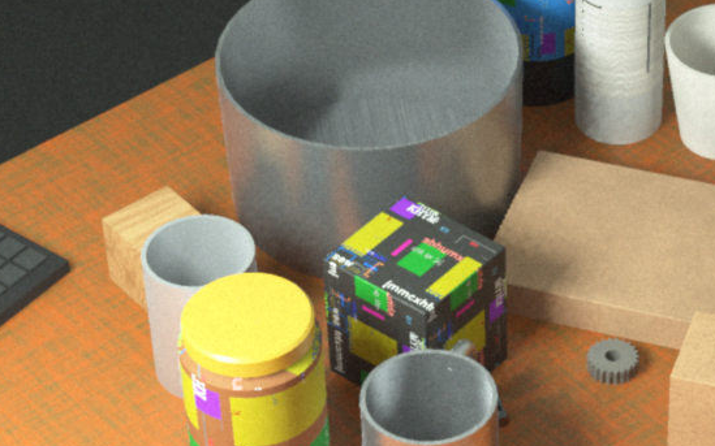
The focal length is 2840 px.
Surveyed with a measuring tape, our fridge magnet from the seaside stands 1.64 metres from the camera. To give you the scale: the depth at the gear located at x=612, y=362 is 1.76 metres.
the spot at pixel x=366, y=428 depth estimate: 1.64 metres
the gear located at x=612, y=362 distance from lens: 1.76 metres
